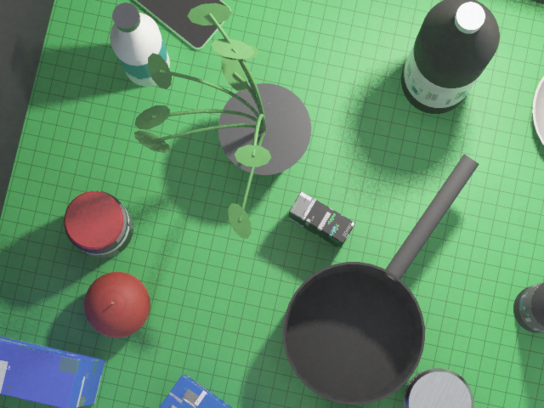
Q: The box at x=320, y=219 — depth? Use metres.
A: 1.55 meters
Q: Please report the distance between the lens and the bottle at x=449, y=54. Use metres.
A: 1.4 meters
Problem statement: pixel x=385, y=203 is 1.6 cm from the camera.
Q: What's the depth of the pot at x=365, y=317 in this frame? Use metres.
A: 1.62 meters
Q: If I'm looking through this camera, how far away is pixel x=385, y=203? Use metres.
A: It looks closer to 1.64 meters, so I'd double-check that 1.6 cm.
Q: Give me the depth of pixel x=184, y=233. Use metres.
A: 1.63 meters
